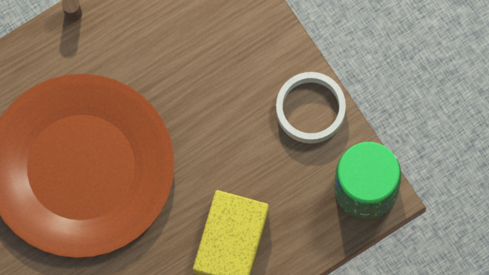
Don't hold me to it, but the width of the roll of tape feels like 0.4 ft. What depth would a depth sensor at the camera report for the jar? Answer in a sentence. The jar is at a depth of 10.2 ft.
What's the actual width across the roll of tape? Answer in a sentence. The span of the roll of tape from edge to edge is 0.3 ft.
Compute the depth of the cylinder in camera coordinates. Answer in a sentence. Seen from the camera, the cylinder lies at a depth of 10.6 ft.
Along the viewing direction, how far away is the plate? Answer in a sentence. In camera coordinates, the plate has a depth of 10.6 ft.
